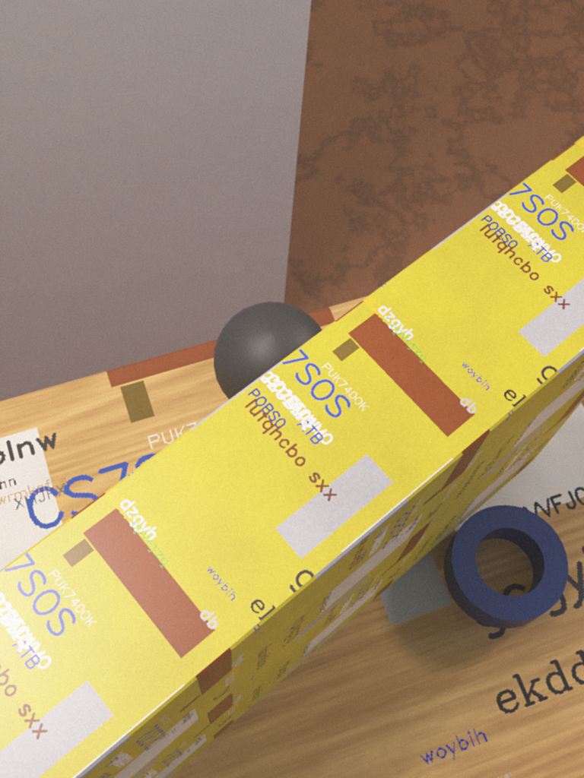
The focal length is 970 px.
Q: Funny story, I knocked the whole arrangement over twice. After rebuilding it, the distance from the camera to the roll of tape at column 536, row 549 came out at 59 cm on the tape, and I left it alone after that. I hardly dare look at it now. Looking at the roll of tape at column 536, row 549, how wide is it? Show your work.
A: Distance from the camera = 59.0 cm (given)
Opposite edges: (461, 527), (551, 607)
Apparent size = sqrt((551 - 461)**2 + (607 - 527)**2) = 120 px
Actual size = distance from the camera * apparent size / focal length = 59.0 * 120 / 970 = 7.3 cm
